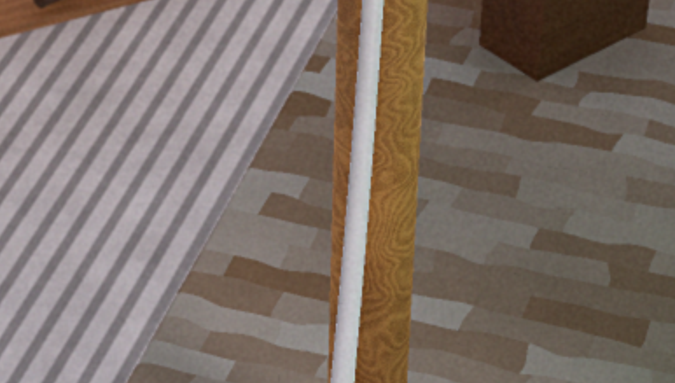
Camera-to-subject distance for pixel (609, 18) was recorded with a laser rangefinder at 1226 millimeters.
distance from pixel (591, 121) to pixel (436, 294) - 160 millimeters
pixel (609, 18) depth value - 1226 millimeters
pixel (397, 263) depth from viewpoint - 871 millimeters
